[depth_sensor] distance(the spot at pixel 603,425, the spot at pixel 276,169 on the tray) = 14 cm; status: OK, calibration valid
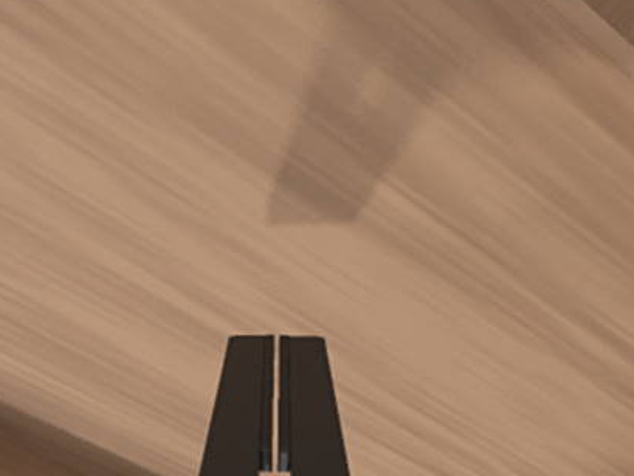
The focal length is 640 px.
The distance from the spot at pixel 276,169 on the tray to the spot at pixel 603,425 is 14 cm.
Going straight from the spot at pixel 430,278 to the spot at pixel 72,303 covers 10 cm.
